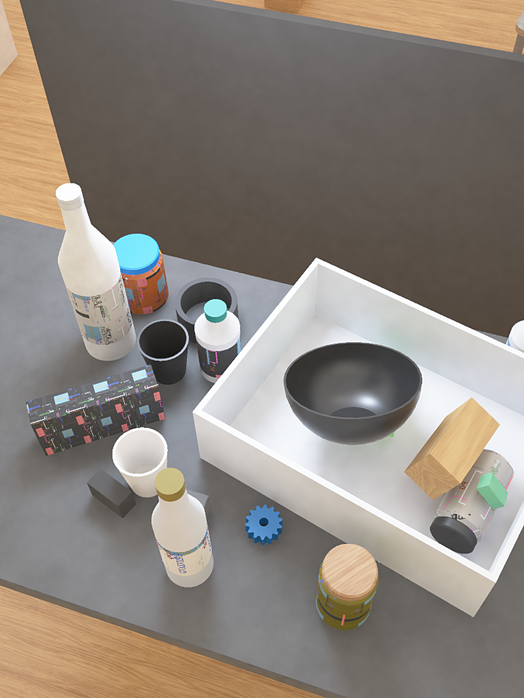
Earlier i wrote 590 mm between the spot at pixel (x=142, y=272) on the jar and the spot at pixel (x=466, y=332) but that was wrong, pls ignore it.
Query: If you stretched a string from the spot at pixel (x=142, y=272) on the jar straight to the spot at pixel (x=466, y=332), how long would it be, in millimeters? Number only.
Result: 461
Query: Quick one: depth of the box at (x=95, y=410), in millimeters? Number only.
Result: 1050
